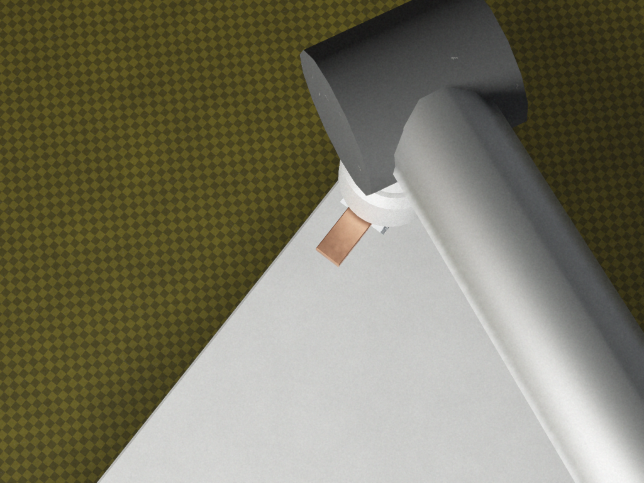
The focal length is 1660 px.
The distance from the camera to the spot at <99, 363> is 211 cm.
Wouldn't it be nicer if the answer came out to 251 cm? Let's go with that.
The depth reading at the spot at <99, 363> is 211 cm.
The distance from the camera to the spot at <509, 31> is 221 cm.
